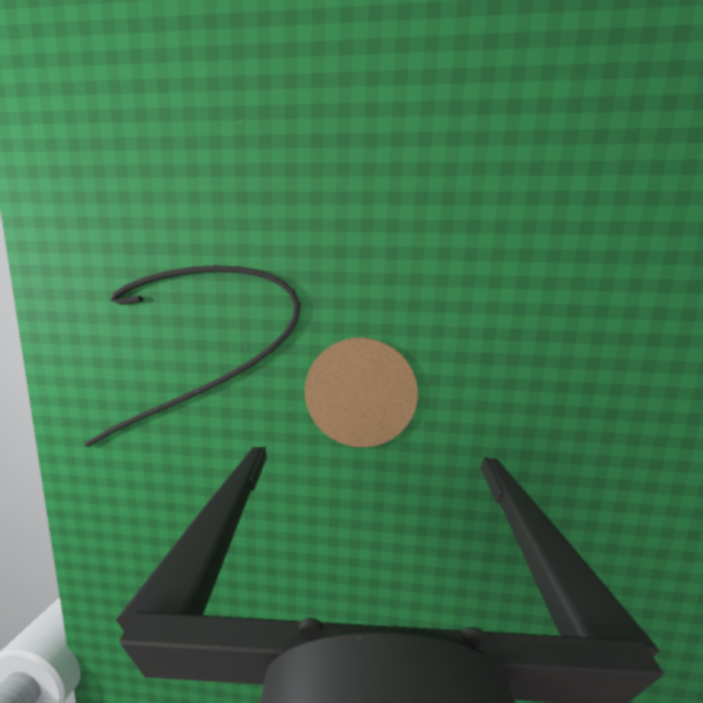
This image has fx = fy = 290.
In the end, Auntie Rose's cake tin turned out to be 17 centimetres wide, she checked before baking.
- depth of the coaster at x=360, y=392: 24 centimetres
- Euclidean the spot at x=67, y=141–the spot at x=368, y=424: 34 centimetres
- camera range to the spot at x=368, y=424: 25 centimetres
